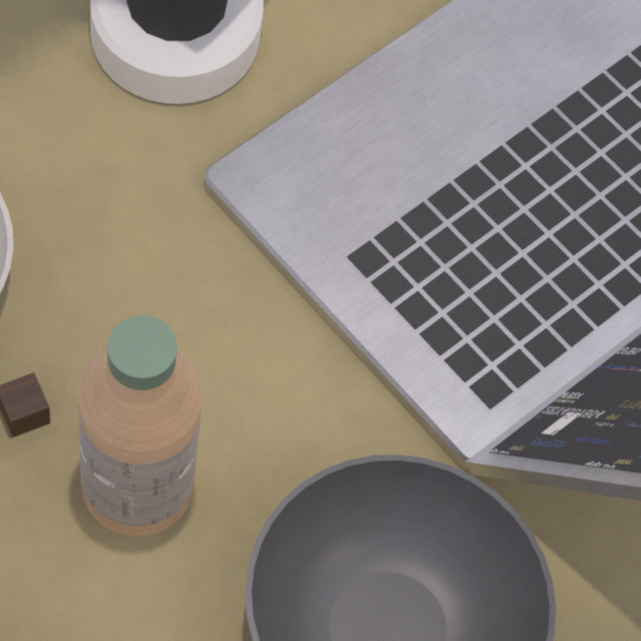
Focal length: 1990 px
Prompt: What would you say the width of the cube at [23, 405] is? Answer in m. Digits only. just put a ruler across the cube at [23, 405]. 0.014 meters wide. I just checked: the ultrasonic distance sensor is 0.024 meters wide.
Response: 0.014

